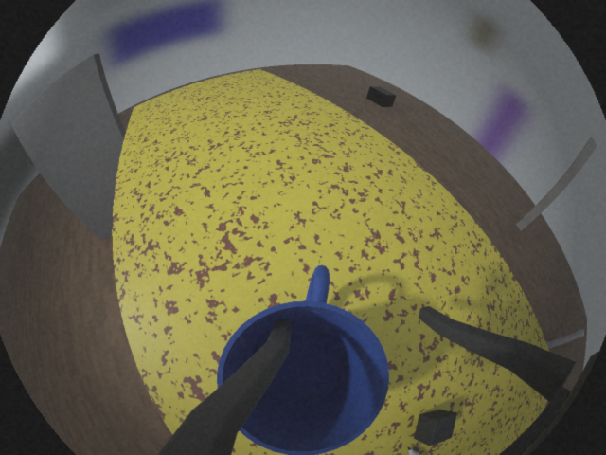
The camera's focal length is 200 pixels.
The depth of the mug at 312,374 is 14.6 cm.
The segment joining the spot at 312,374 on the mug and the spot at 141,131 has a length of 60.1 cm.
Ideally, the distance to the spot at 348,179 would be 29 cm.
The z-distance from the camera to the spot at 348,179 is 29.2 cm.
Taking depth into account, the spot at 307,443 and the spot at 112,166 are 127.5 cm apart.
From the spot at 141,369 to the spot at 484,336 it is 28.4 cm.
